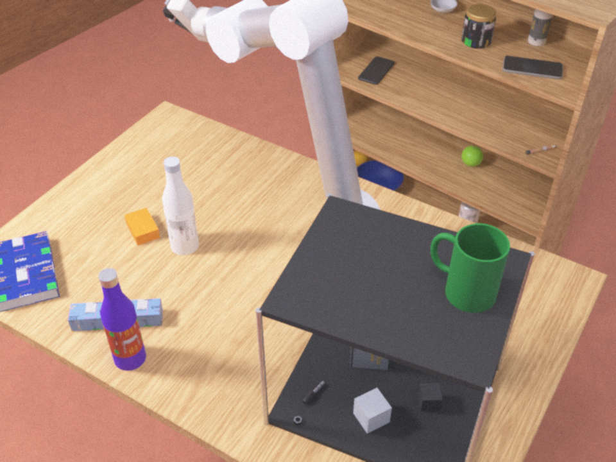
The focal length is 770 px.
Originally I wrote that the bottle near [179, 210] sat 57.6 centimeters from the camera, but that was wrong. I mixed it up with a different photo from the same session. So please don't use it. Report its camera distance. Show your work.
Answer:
Actual span ~ 5.9 cm
Edge pixels: (163, 208), (193, 203)
Span in pixels = sqrt((193 - 163)**2 + (208 - 203)**2) = 30 px
Depth = focal length * actual span / span in pixels = 770 * 5.9 / 30 = 151.4 cm
